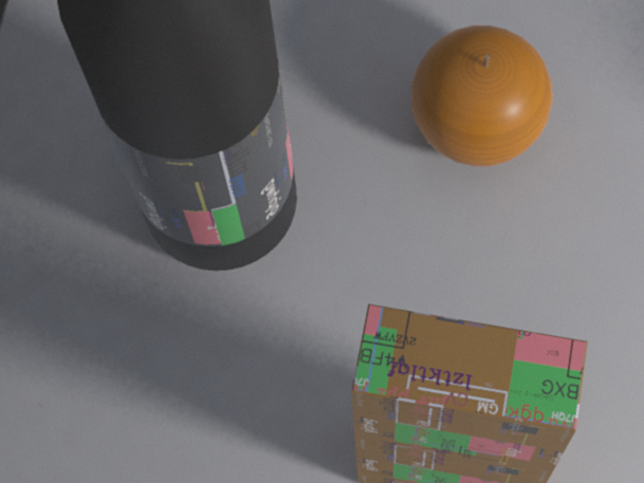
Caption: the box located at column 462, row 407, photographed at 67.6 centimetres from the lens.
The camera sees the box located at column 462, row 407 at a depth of 67.6 centimetres.
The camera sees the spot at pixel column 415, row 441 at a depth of 75.5 centimetres.
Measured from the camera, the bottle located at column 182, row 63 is 68.7 centimetres away.
